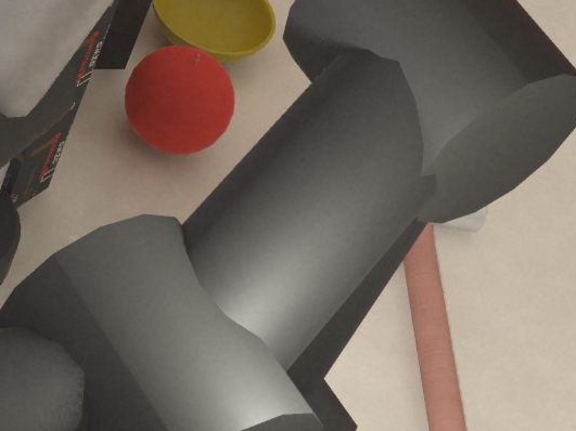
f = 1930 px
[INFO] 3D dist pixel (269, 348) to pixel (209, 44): 28.2 inches
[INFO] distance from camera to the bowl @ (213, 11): 60.2 inches
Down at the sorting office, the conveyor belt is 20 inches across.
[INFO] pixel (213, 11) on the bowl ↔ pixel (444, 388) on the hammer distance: 15.1 inches
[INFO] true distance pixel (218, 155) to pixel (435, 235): 6.9 inches
